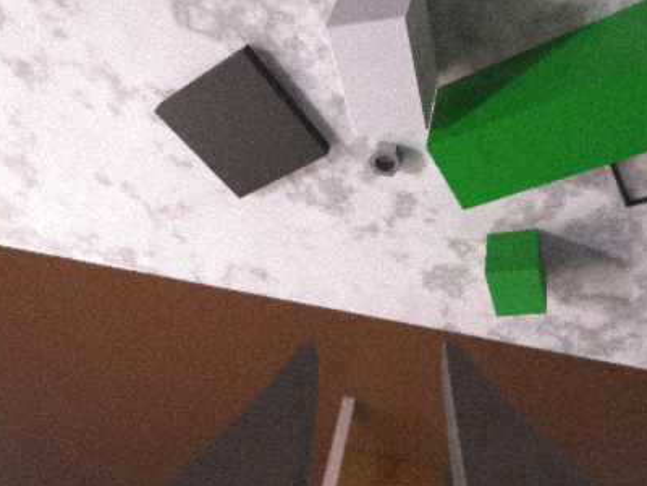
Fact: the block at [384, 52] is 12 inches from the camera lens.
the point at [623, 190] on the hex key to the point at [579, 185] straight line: 1 inch
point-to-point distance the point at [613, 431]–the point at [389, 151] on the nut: 58.9 inches
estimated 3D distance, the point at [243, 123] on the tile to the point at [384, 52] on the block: 5.1 inches
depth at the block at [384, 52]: 12 inches
